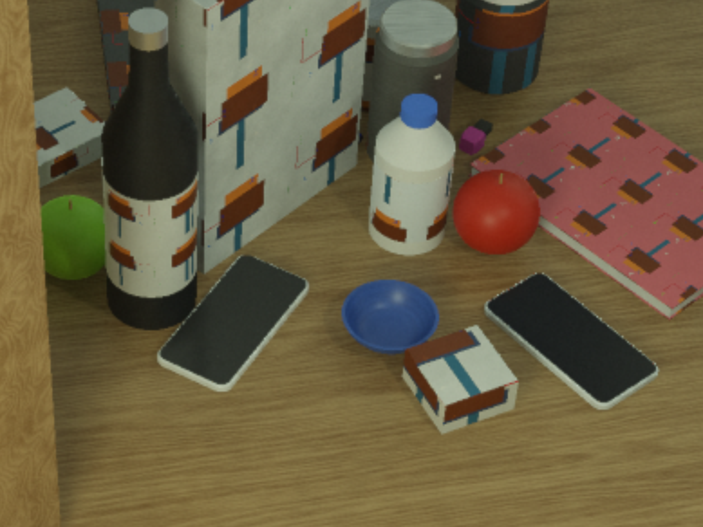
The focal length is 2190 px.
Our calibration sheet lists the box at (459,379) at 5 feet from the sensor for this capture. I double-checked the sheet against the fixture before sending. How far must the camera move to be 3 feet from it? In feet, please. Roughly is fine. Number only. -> 2
